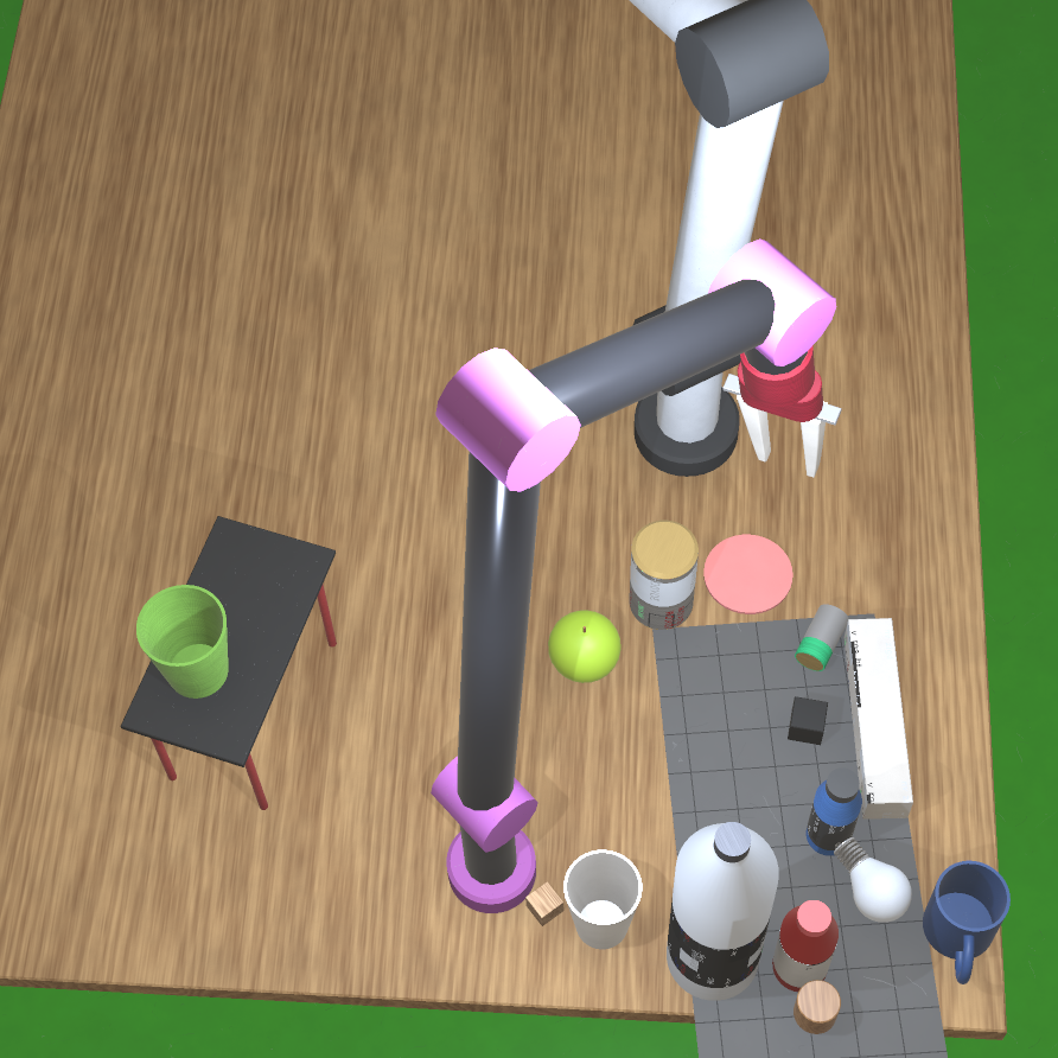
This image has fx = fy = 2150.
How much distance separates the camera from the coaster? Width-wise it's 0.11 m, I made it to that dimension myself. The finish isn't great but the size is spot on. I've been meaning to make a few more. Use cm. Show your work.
Actual span ≈ 11.0 cm (from the question)
Edges: (703, 574), (791, 574)
Span in pixels = 791 - 703 = 88 px
Distance = focal length × actual span / span in pixels = 2150 × 11.0 / 88 = 268.8 cm
